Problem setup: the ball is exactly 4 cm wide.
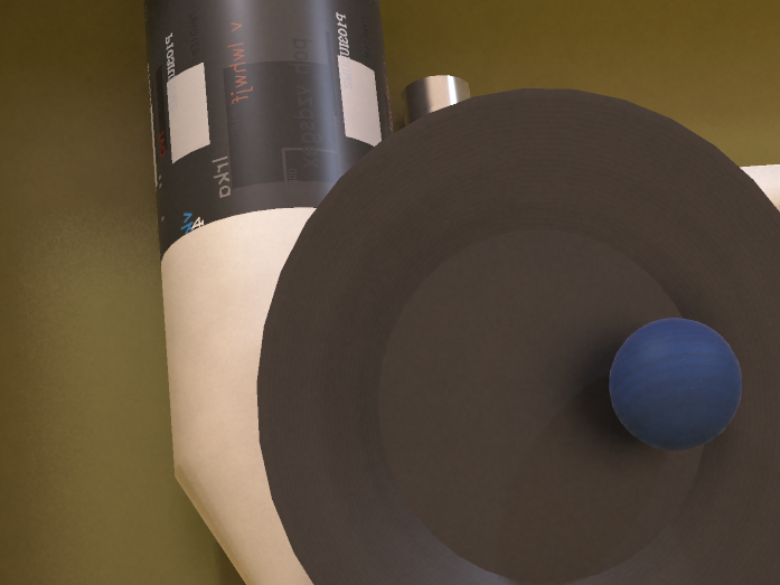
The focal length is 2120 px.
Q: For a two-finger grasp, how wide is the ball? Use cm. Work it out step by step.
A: Actual size ≈ 4.0 cm (given)
There's nothing to calculate: the width is 4.0 cm.
